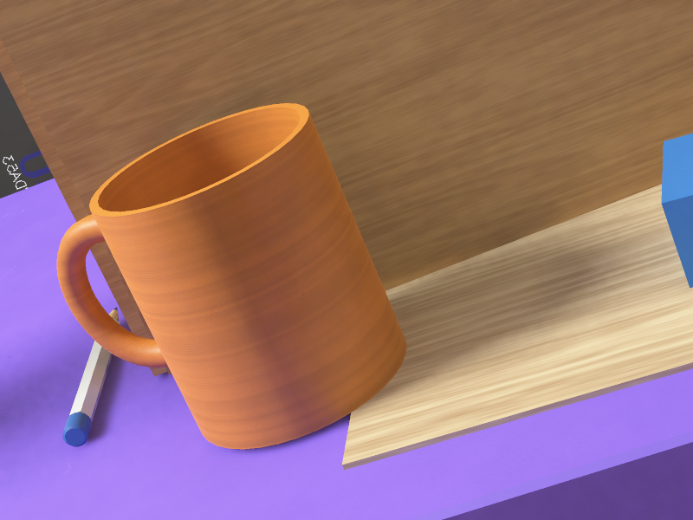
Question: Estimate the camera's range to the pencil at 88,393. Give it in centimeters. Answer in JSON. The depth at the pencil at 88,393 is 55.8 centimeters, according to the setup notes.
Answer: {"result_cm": 55.8}

